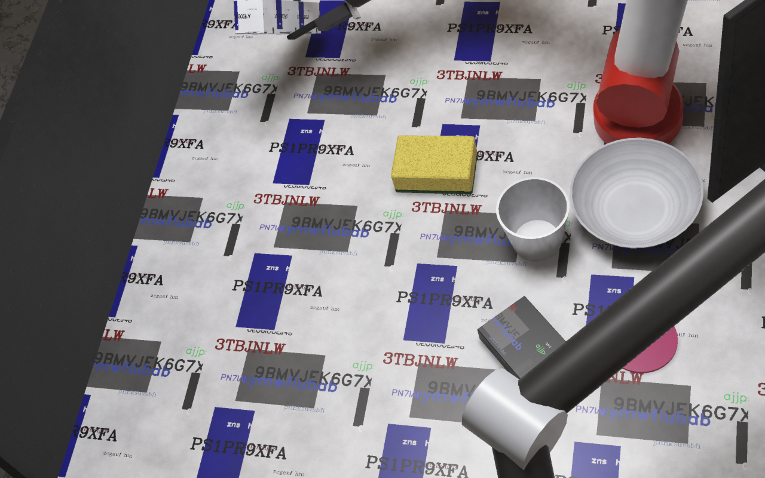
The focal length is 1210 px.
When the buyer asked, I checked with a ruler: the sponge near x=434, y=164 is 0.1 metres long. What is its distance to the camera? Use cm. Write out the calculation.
True size = 10.0 cm (from the question)
Edges: (393, 163), (476, 165)
Size in pixels = √((476 - 393)² + (165 - 163)²) = 83 px
Depth = focal length · true size / size in pixels = 1210 · 10.0 / 83 = 145.8 cm
